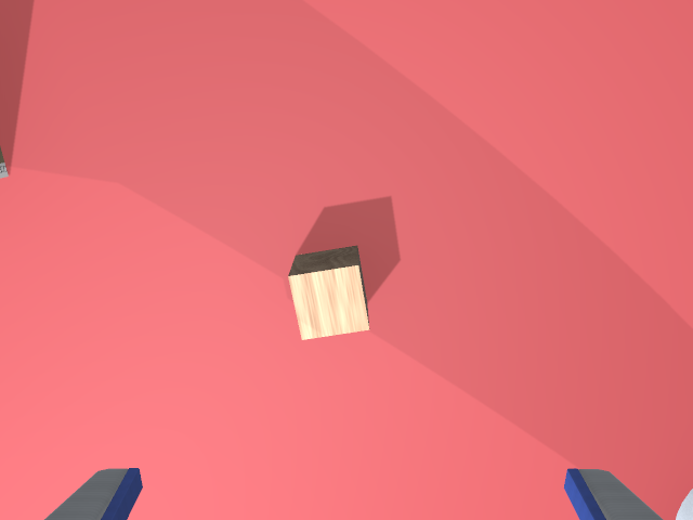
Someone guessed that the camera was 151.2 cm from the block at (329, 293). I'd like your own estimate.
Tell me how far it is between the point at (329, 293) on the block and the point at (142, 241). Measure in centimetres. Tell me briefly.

Around 9.4 cm, point to point.

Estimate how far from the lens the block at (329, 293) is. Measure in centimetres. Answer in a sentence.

The block at (329, 293) sits about 21.3 cm away.

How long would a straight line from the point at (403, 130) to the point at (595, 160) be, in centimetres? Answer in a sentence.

They're about 8.6 cm apart.

